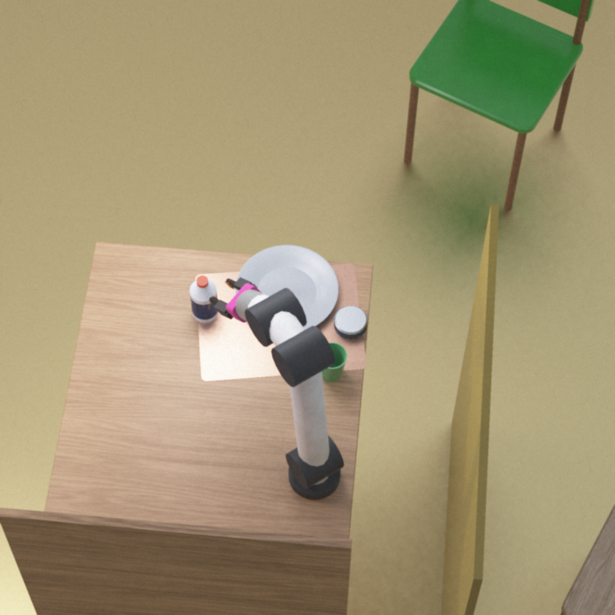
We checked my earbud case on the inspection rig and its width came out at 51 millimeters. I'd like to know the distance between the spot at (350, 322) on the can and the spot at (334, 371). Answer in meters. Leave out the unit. 0.17
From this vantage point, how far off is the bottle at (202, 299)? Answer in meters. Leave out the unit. 4.12
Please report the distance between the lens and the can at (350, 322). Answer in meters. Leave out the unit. 4.17
